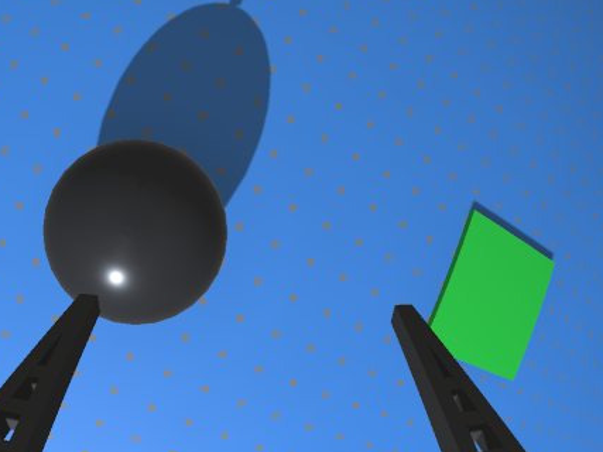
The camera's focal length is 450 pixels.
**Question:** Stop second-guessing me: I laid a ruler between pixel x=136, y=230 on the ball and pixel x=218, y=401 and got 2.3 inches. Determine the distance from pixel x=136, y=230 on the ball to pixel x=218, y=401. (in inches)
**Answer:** 2.3

